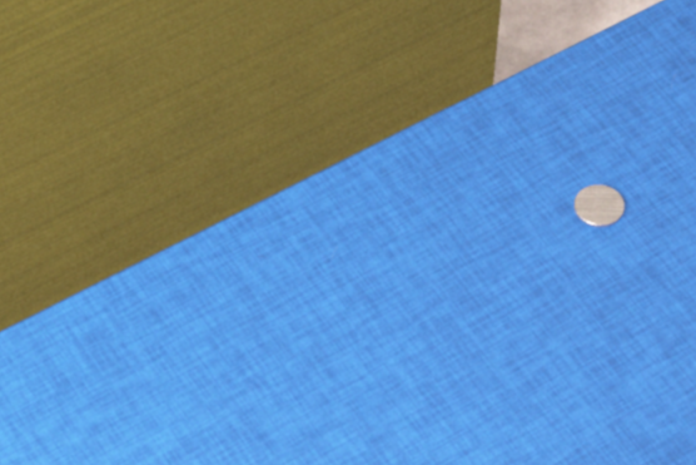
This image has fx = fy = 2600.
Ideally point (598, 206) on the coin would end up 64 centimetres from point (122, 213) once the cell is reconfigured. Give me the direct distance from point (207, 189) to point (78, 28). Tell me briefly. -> It's about 21.1 centimetres.
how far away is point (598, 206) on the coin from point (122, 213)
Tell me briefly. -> roughly 55.5 centimetres
